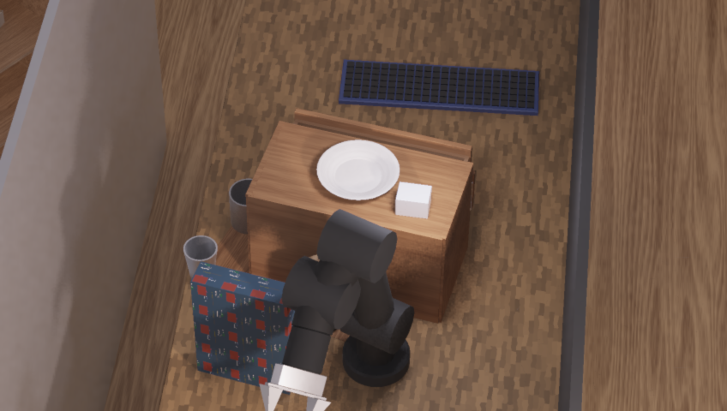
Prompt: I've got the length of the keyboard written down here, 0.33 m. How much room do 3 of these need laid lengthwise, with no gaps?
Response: 0.99 m.

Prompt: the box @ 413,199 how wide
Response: 0.05 m.

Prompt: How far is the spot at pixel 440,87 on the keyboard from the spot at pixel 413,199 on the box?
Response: 0.51 m.

